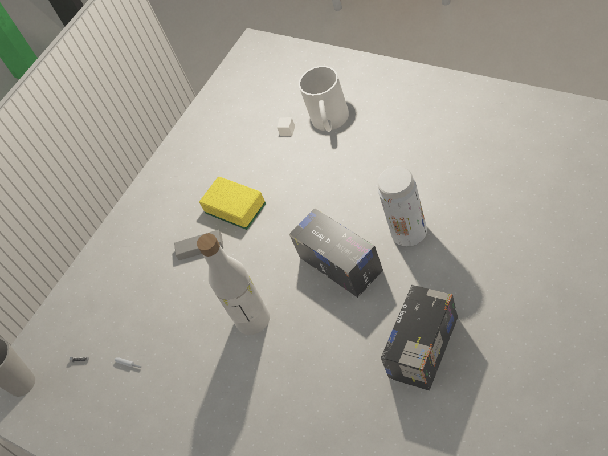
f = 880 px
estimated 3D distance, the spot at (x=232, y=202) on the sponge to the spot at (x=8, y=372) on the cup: 0.5 metres.
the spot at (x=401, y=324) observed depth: 1.3 metres.
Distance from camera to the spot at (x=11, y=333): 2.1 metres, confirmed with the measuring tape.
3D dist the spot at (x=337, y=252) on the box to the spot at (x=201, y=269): 0.3 metres.
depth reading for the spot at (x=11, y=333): 2.1 metres.
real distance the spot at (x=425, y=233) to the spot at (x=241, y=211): 0.4 metres.
